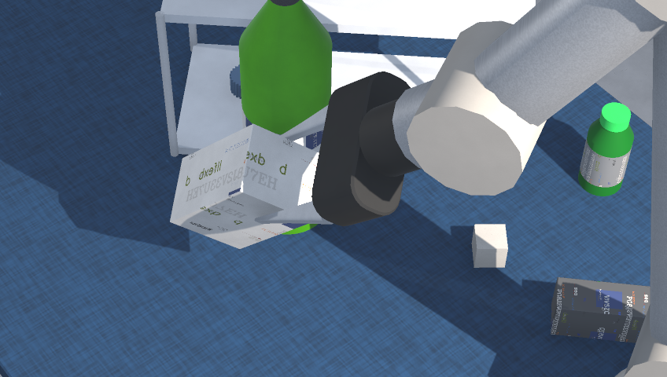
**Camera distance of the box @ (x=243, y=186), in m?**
approximately 1.254 metres

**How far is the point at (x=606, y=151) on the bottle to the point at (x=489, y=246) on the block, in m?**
approximately 0.162 metres

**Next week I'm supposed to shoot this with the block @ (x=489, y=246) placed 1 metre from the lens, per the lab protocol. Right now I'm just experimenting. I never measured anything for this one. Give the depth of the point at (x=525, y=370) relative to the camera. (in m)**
approximately 1.375 metres

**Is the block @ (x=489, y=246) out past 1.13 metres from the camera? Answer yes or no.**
yes

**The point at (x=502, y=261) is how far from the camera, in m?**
approximately 1.448 metres

